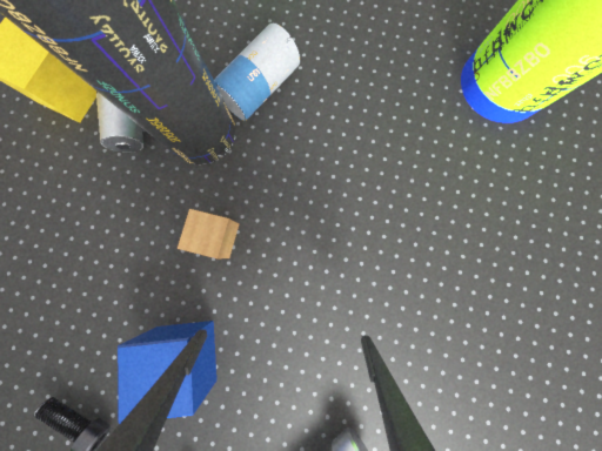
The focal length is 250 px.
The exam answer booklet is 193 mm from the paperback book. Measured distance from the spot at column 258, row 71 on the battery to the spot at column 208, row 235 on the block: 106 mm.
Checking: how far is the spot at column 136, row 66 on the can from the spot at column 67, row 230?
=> 144 mm
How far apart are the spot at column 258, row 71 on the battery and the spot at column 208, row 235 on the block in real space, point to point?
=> 106 mm
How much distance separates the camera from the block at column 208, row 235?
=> 144 mm
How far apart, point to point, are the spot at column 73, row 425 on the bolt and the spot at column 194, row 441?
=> 69 mm
